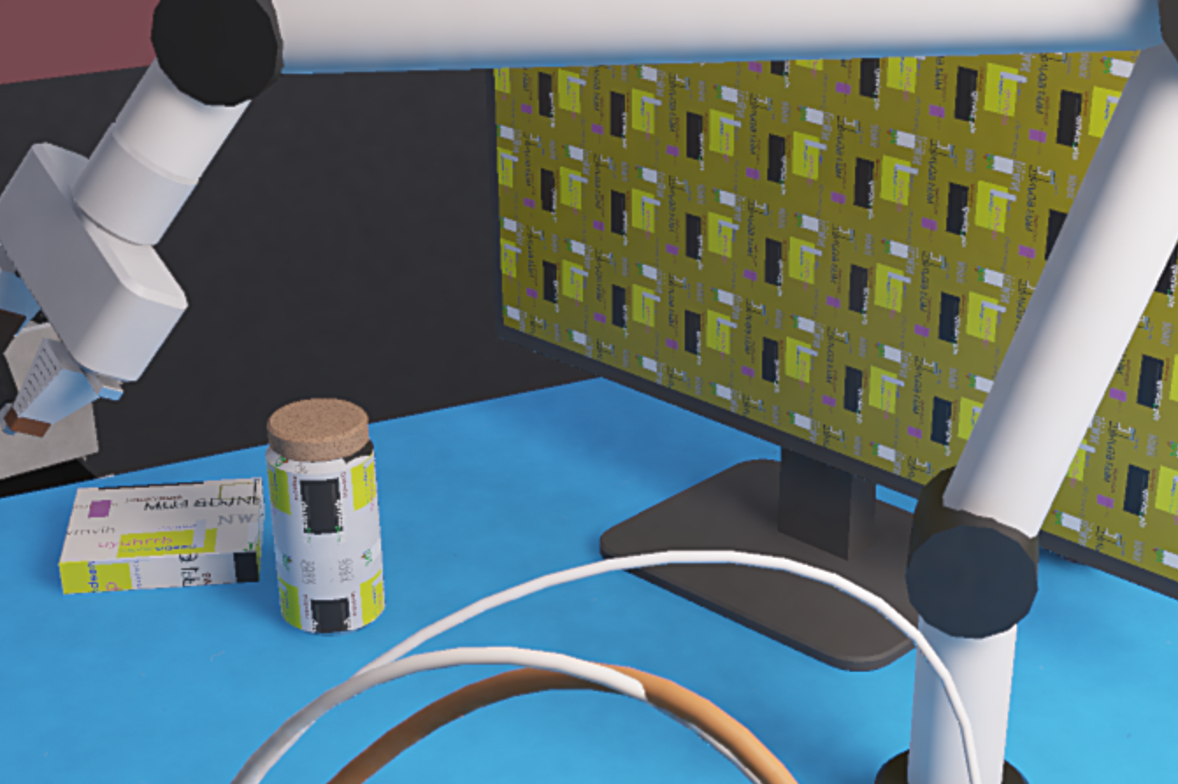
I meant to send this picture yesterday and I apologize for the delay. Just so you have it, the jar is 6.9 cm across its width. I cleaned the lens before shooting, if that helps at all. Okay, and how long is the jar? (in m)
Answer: 0.158 m
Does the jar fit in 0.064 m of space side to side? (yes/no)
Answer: no
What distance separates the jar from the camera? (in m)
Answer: 1.31 m
